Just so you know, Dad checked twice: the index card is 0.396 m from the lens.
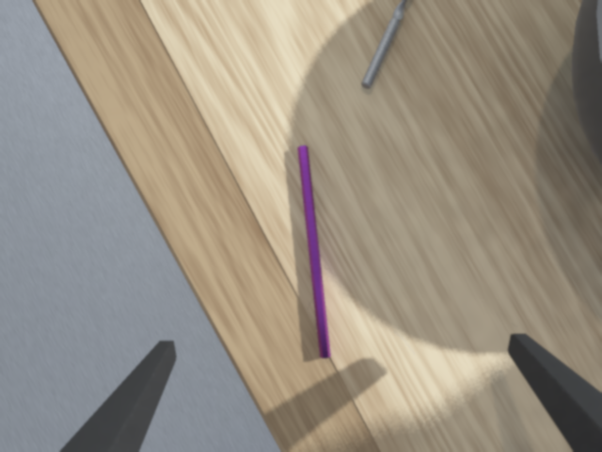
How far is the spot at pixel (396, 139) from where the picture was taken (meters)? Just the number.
0.158
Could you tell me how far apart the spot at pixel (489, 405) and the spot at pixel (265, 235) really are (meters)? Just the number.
0.108
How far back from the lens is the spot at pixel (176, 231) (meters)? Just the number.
0.154
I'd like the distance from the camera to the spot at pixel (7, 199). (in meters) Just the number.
0.845
